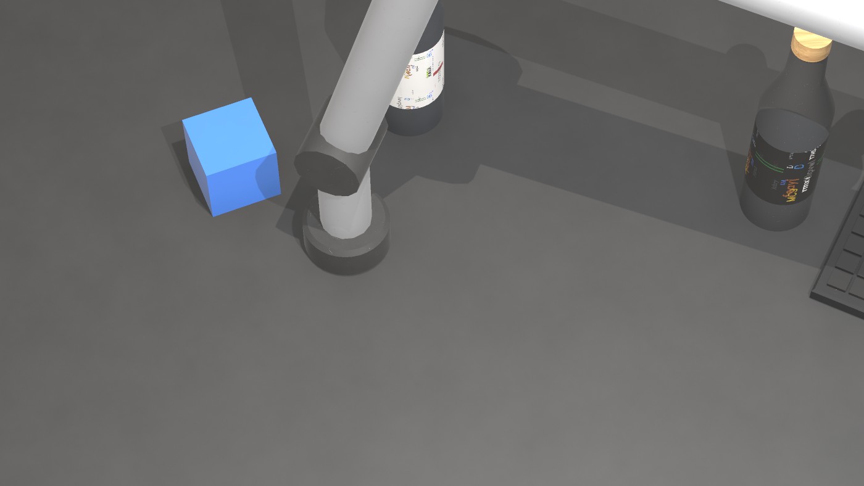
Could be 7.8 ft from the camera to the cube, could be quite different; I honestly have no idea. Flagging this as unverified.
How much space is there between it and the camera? 5.9 ft
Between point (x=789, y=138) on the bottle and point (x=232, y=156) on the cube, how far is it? 1.5 ft
